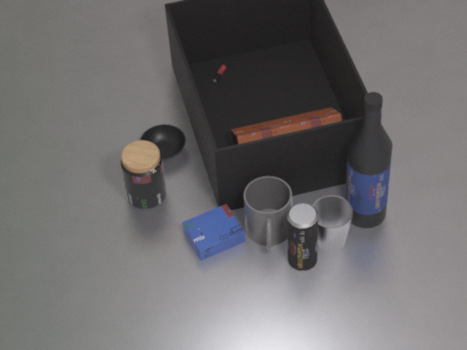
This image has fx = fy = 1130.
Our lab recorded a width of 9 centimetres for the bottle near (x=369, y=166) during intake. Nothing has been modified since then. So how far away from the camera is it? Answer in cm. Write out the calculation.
Physical span = 9.0 cm (given)
Edge pixels: (347, 158), (390, 161)
Apparent span = √((390 − 347)² + (161 − 158)²) = 43 px
Distance from the camera = focal length × physical span / apparent span = 1130 × 9.0 / 43 = 236.5 cm
